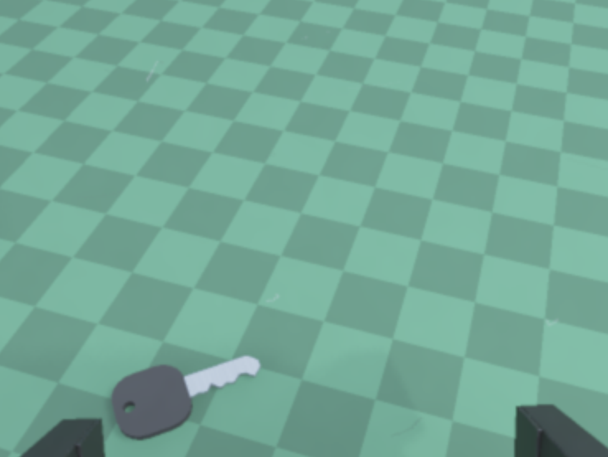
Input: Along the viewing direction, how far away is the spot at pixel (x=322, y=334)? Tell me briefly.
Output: About 227 mm.
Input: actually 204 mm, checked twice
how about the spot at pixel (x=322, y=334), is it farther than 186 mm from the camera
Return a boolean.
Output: True
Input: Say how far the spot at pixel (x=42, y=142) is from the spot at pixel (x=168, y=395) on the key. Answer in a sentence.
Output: It comes to 143 mm.
